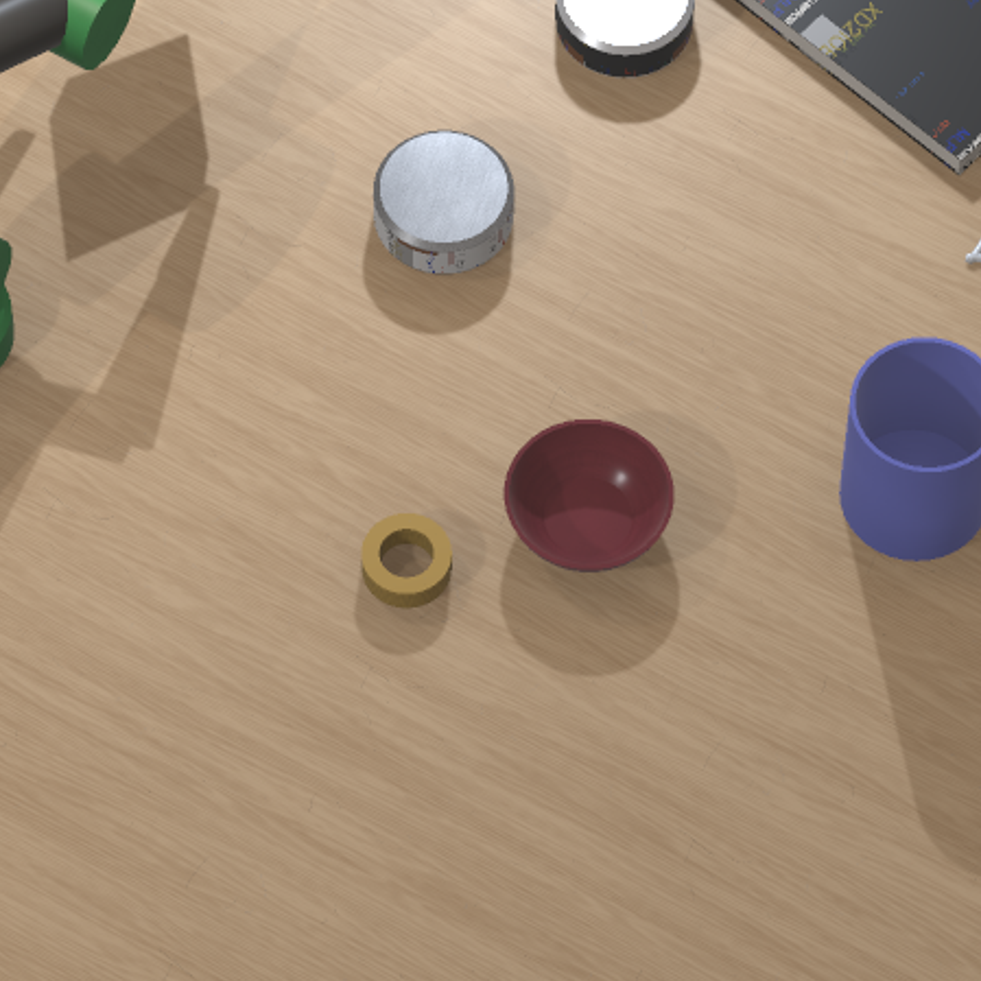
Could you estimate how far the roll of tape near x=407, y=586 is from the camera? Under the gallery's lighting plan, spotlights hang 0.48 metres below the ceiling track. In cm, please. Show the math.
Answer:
True span ≈ 5.2 cm
Opposite edges: (361, 560), (451, 560)
Span in pixels = 451 - 361 = 90 px
Focal length ≈ 6230 px
Distance from the camera = focal length * true span / span in pixels = 6230 * 5.2 / 90 = 360.0 cm
